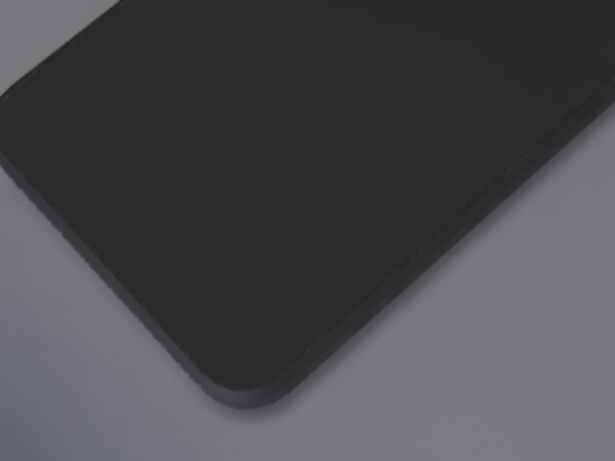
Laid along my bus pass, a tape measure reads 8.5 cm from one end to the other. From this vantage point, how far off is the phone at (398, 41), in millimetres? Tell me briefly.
Maybe 255 mm.
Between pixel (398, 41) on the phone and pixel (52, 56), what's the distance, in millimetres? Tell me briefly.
Straight line: 59 mm.
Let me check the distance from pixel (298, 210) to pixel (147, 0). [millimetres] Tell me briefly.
Straight line: 48 mm.
